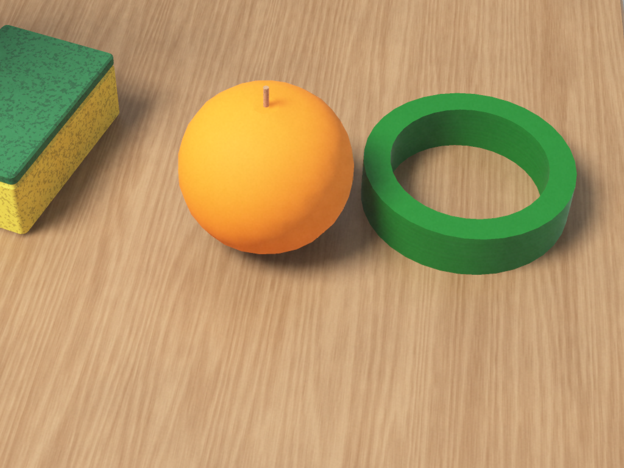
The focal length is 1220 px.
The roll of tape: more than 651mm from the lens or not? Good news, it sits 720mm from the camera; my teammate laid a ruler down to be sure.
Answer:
Yes
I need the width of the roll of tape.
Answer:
129mm
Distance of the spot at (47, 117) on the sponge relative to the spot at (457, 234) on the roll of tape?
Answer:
260mm
